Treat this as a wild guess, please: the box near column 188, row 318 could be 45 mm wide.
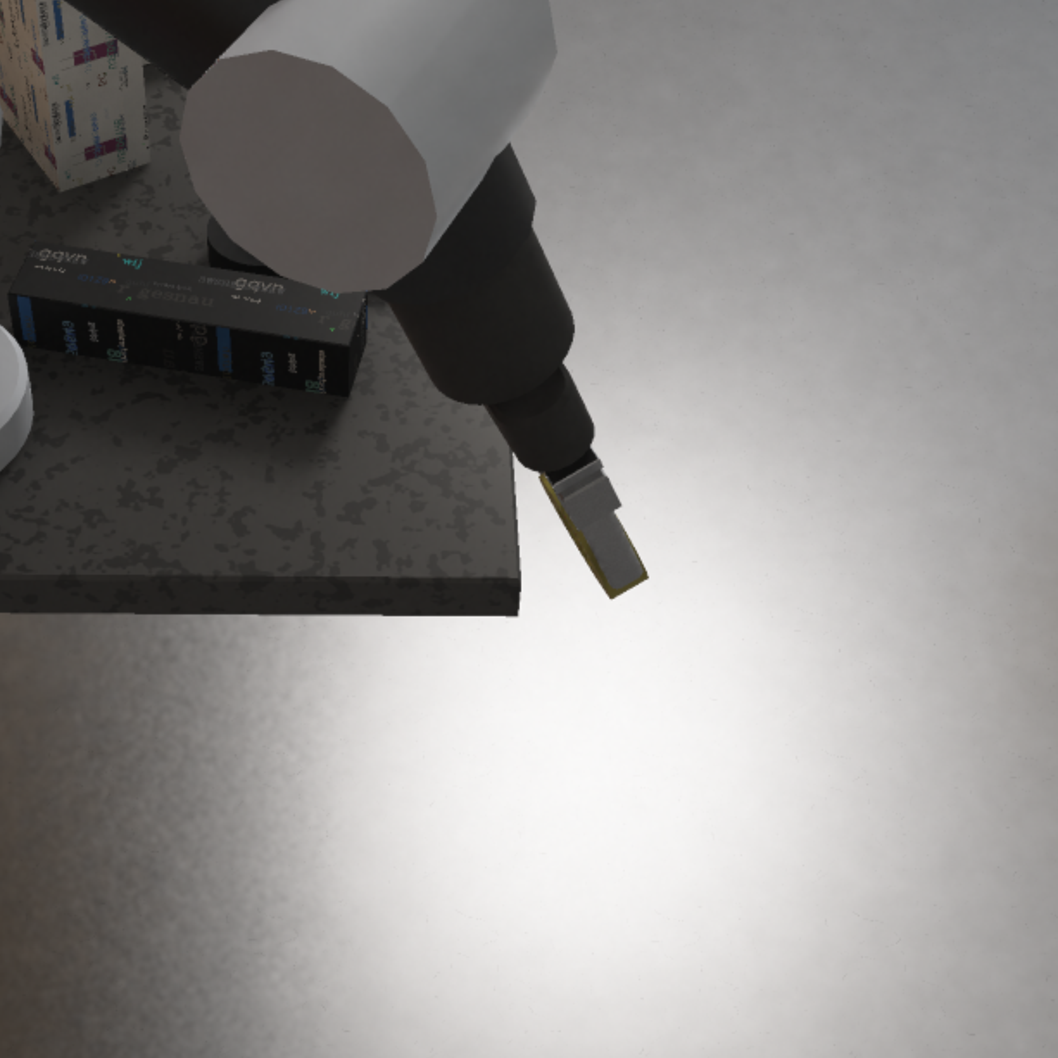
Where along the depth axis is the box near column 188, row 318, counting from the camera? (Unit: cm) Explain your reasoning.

Physical span ≈ 5.8 cm
Opposite edges: (179, 370), (195, 266)
Span in pixels = √((195 - 179)² + (370 - 266)²) = 105 px
Focal length ≈ 2010 px
Distance from the camera = focal length · physical span / span in pixels = 2010 · 5.8 / 105 = 111.0 cm
